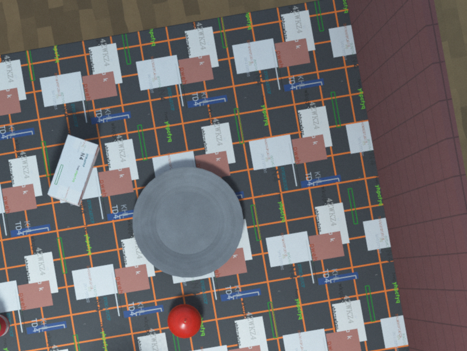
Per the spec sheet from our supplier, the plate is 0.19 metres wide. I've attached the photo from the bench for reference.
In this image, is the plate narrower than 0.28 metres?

yes

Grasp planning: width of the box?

0.06 metres

